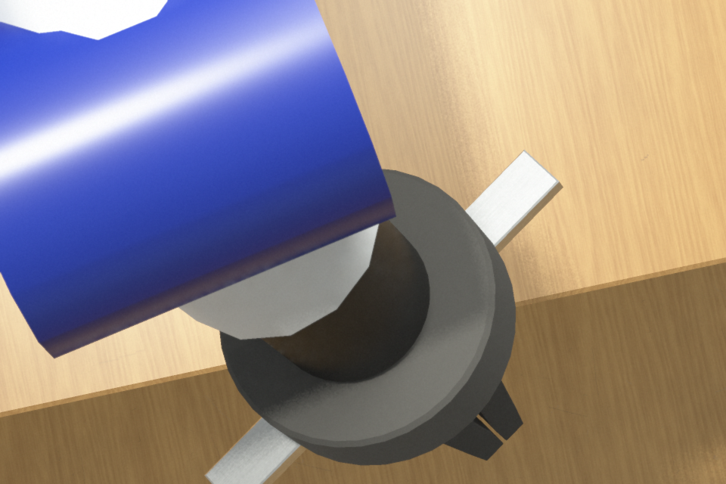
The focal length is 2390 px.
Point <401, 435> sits 64.4 centimetres from the camera.
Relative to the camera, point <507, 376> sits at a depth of 173.3 centimetres.
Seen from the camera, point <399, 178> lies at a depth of 66.6 centimetres.
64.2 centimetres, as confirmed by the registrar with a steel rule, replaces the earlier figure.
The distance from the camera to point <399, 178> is 64.2 centimetres.
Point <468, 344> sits 62.1 centimetres from the camera.
